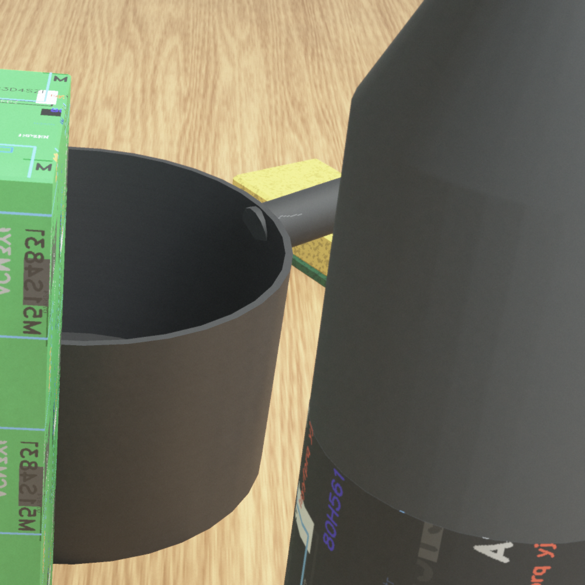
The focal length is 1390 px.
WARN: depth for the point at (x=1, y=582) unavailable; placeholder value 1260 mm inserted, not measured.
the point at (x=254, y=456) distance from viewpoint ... 553 mm
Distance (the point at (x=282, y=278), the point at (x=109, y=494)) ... 102 mm
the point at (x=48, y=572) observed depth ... 448 mm
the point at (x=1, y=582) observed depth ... 386 mm
